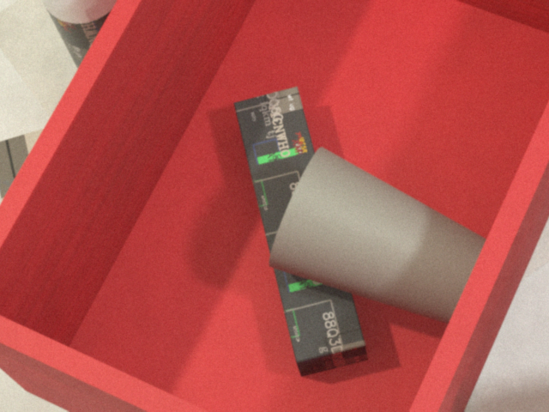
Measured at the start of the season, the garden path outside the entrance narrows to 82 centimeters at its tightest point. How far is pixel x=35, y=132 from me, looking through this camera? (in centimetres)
94 centimeters.
